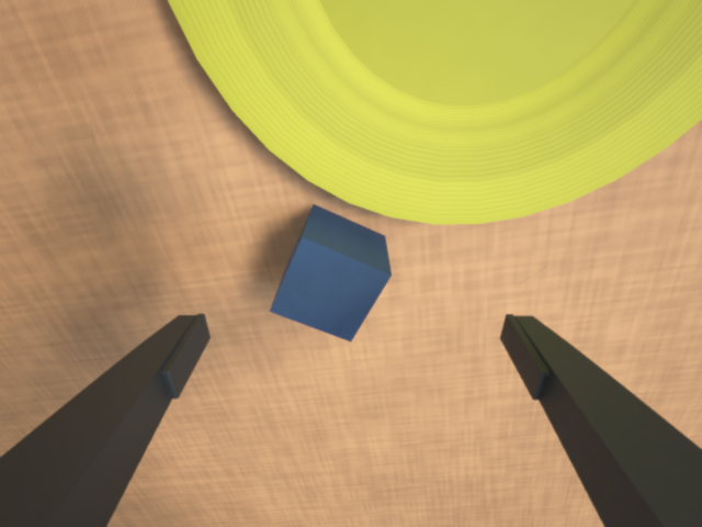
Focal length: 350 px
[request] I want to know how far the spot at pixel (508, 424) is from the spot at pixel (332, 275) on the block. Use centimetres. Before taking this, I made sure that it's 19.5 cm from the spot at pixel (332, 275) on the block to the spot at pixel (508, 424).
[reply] 19.5
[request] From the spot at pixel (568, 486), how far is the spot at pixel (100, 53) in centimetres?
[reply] 41.8
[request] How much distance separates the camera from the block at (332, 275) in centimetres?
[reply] 15
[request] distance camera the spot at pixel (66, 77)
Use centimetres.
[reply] 15.2
